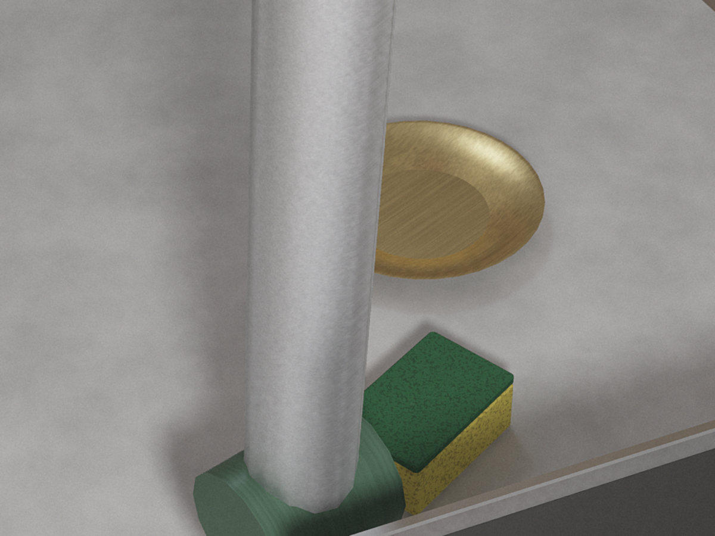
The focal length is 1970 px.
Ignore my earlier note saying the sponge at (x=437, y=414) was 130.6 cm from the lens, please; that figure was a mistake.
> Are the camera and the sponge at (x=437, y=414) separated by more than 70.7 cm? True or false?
True.
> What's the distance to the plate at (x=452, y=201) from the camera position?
Roughly 126.9 cm.
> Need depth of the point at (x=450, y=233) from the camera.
Roughly 124.5 cm.
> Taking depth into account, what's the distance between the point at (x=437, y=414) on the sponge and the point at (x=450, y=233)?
Roughly 19.7 cm.
